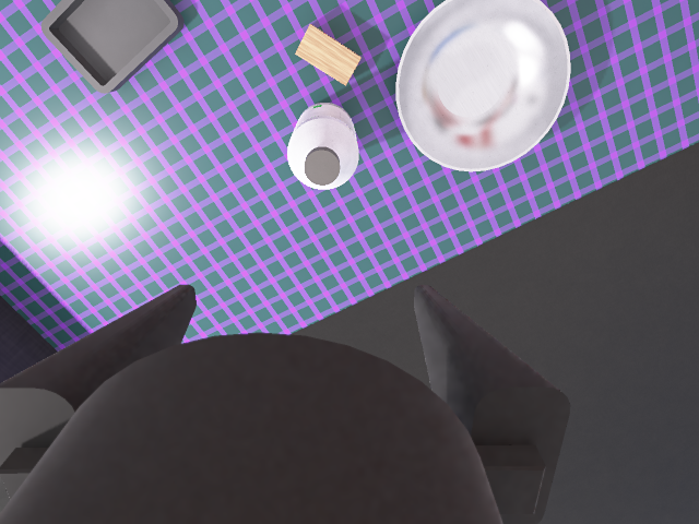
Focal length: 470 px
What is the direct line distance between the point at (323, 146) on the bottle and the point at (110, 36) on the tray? 266 millimetres
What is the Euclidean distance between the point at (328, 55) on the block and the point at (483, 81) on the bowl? 168 millimetres
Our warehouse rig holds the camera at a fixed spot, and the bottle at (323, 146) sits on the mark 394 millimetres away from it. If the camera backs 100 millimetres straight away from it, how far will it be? 494 millimetres
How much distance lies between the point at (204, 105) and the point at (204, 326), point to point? 288 millimetres
